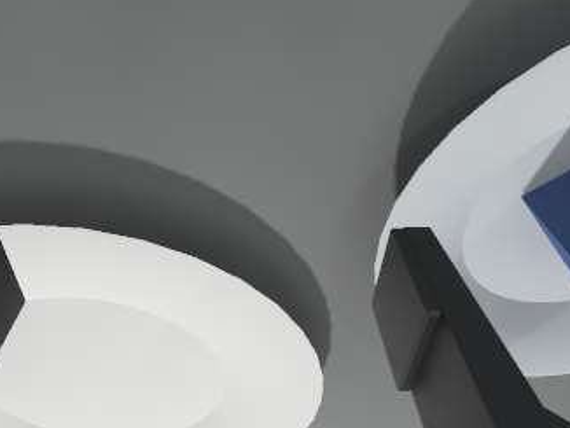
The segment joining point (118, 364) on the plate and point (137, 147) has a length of 5.3 in.
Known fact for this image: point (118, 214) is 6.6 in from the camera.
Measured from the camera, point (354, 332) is 8.9 in away.
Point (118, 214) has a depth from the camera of 6.6 in.
